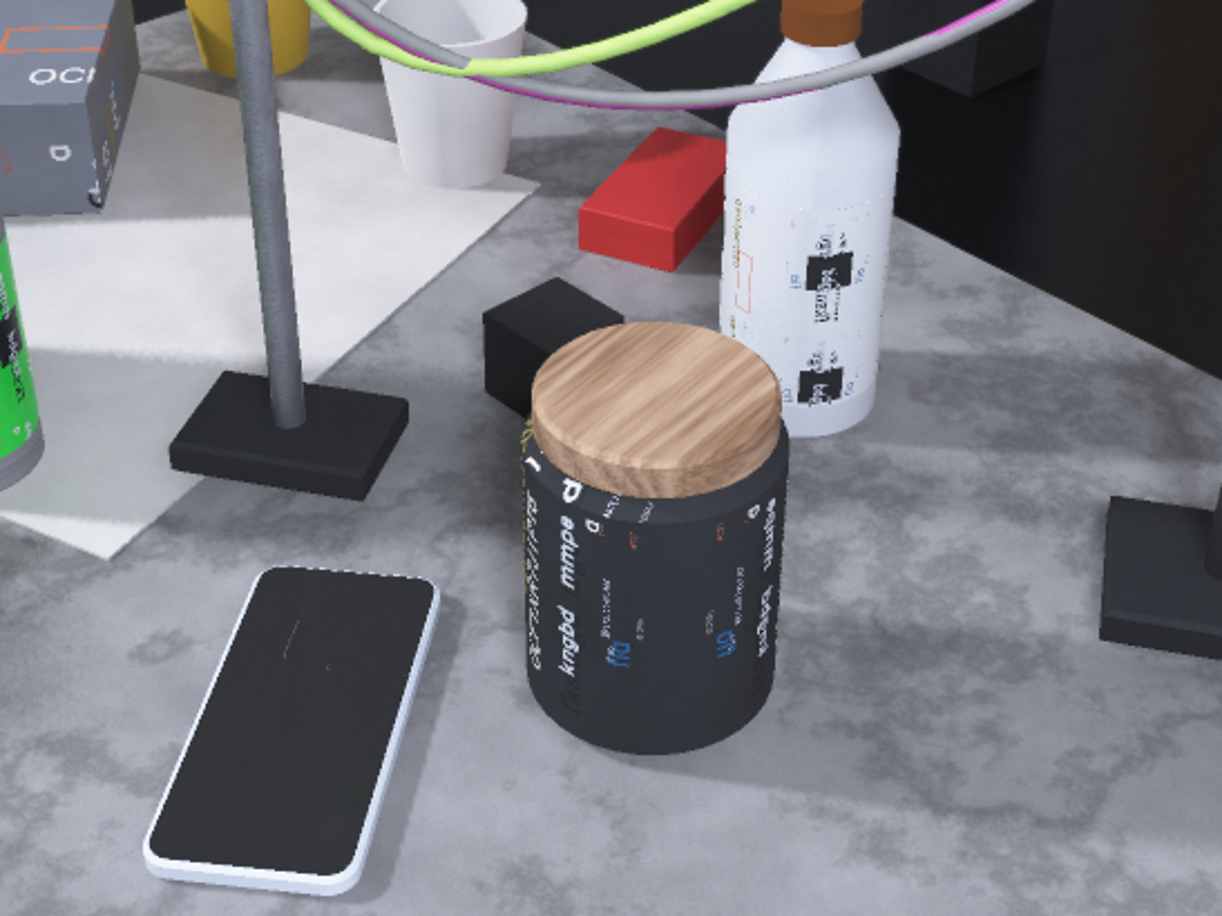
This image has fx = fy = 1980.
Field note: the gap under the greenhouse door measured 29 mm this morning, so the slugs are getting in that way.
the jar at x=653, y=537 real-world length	140 mm
